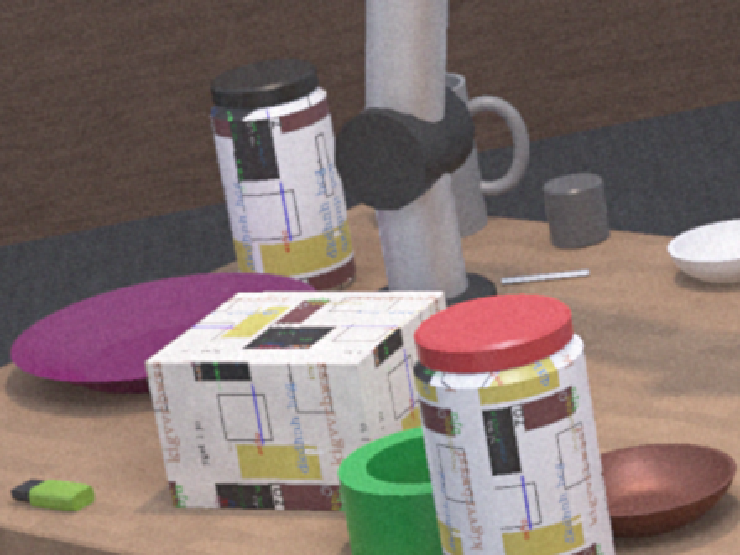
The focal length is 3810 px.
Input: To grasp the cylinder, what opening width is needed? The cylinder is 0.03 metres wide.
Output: 0.03 metres
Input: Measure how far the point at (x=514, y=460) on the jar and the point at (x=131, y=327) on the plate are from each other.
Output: approx. 0.5 metres
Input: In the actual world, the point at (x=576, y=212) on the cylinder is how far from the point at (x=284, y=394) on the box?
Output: approx. 0.35 metres
